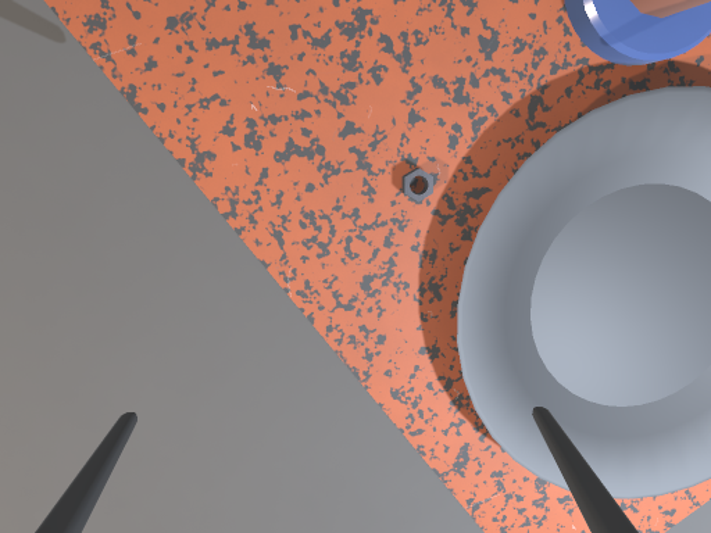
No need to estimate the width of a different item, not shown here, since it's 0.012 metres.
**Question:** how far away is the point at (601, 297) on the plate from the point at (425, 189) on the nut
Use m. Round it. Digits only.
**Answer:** 0.13

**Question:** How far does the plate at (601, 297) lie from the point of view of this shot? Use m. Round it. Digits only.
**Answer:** 0.33

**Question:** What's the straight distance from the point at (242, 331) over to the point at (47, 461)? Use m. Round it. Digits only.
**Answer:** 0.14

